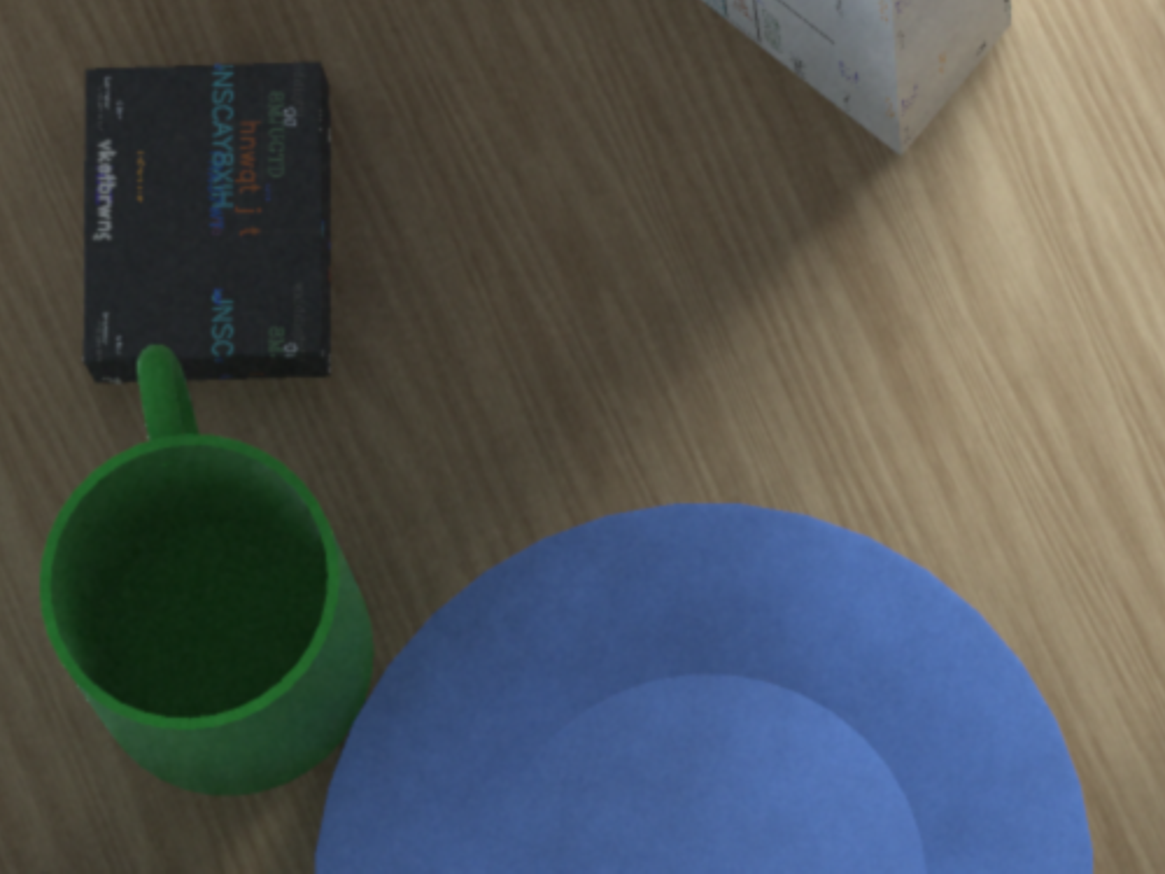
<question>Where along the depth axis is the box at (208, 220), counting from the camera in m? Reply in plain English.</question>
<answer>The box at (208, 220) sits 2 meters from the camera.</answer>
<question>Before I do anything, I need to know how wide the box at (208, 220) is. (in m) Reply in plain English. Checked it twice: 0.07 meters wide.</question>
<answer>The true width of the box at (208, 220) is 0.07 meters.</answer>
